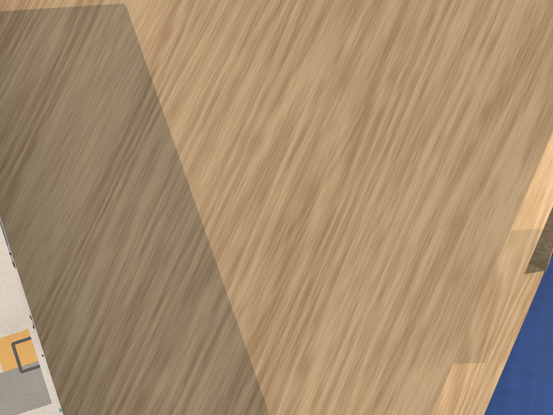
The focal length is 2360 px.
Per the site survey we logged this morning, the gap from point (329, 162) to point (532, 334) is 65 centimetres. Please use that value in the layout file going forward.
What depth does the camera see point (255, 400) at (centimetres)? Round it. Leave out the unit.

99

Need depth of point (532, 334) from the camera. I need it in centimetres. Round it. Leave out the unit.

165

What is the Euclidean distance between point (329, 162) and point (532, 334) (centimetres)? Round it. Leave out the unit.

65

